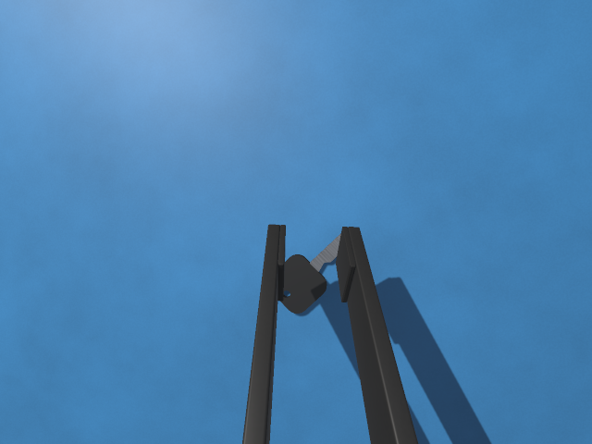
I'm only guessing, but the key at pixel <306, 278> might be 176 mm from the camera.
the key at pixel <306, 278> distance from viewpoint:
146 mm
